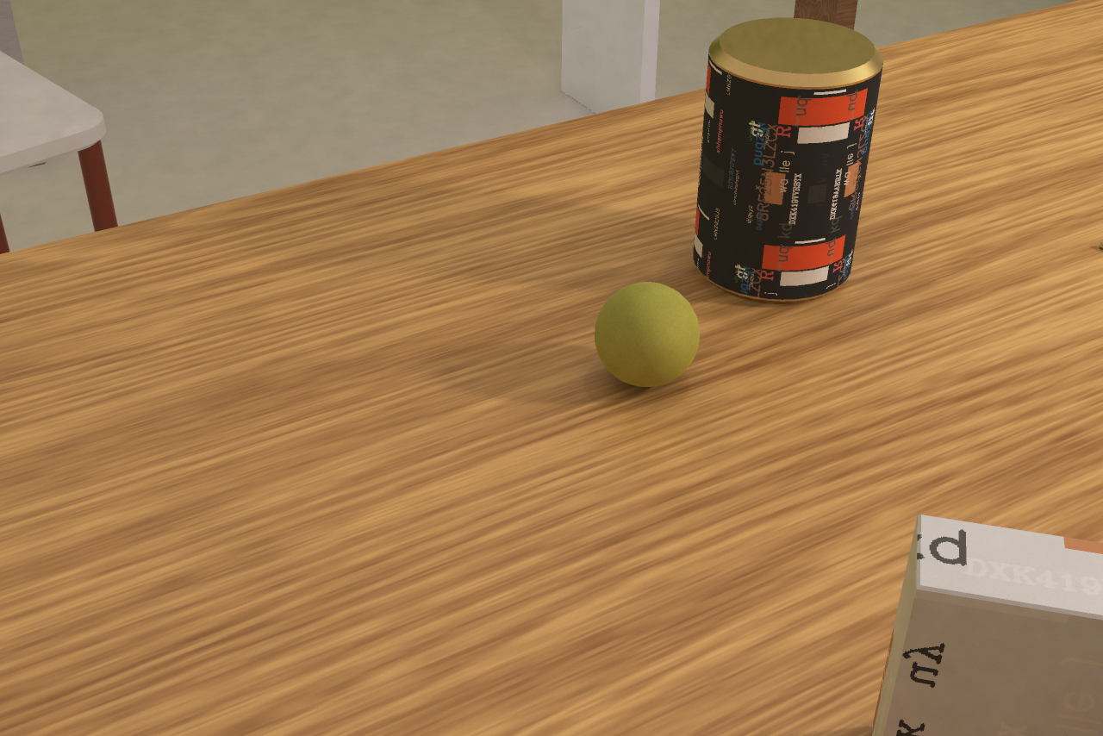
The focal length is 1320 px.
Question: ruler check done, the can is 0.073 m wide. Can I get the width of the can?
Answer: 0.073 m

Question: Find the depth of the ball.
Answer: about 0.528 m

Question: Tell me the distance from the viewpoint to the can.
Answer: about 0.566 m

